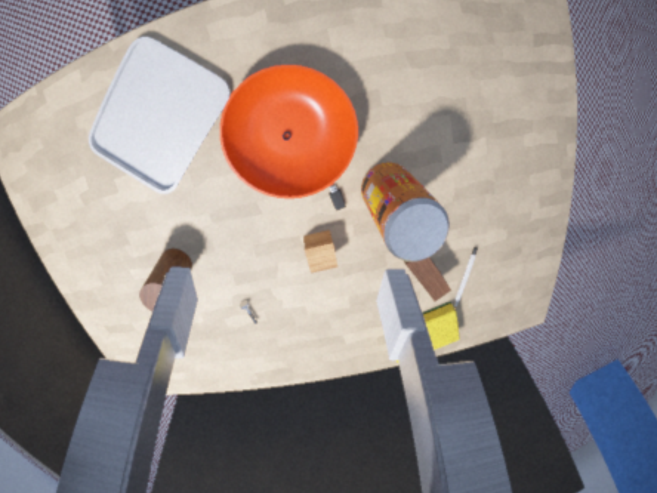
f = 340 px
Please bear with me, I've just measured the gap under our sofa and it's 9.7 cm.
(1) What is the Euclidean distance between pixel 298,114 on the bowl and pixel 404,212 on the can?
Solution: I'd say 16.3 cm.
